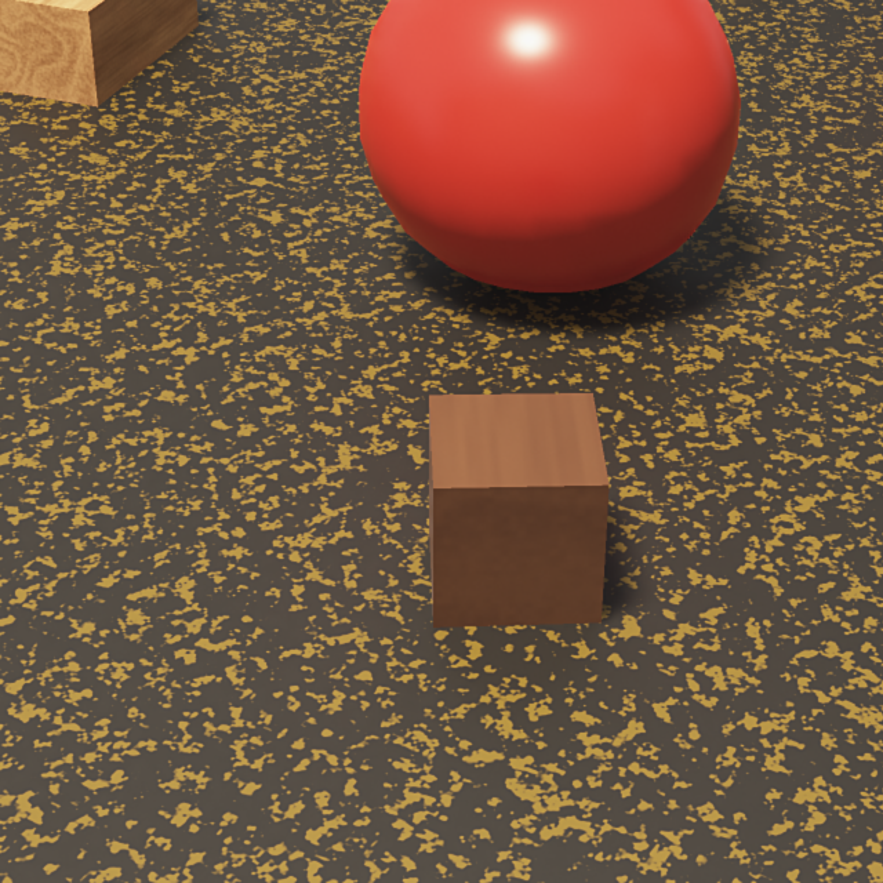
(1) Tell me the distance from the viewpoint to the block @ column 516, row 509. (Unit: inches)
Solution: Roughly 13.1 inches.
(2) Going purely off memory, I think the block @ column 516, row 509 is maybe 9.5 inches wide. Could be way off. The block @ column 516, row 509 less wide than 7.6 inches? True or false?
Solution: True
